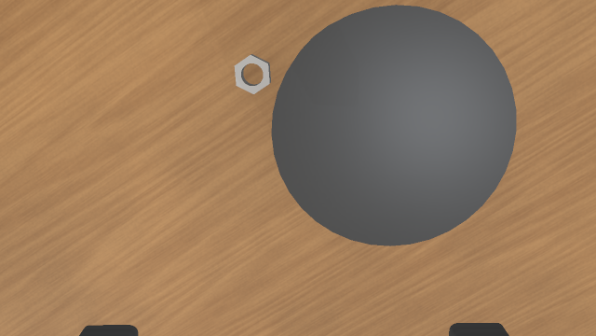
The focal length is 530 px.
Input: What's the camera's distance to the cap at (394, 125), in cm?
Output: 13.1 cm.
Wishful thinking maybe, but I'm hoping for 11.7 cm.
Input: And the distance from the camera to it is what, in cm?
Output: 13.1 cm.
